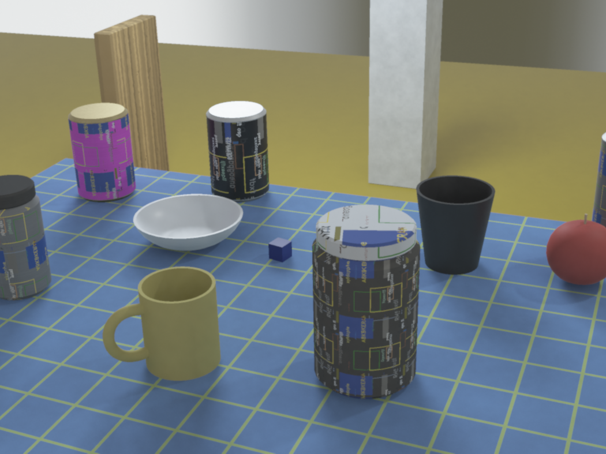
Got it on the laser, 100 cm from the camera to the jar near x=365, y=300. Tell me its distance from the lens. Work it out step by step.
Distance from the camera = 100.0 cm (as stated)
There's nothing to calculate: the depth is 100.0 cm.
